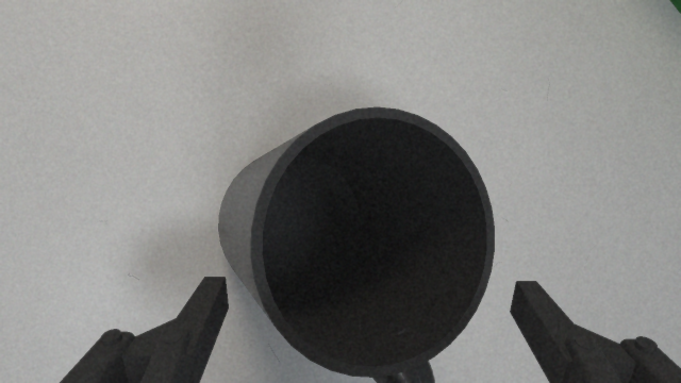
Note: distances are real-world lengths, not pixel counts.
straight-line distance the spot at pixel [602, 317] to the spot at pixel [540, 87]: 6.3 in.
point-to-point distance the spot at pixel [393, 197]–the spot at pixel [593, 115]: 7.5 in.
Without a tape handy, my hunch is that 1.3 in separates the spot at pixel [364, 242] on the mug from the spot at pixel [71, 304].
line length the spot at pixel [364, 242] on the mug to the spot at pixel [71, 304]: 5.3 in.
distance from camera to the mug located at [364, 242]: 8.5 in.
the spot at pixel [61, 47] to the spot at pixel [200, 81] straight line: 2.3 in.
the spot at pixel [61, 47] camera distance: 7.3 in.
